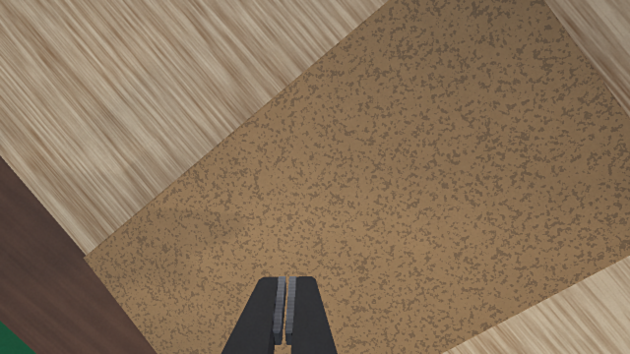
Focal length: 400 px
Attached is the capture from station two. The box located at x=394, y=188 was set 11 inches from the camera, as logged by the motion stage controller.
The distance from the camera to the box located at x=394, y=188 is 11 inches.
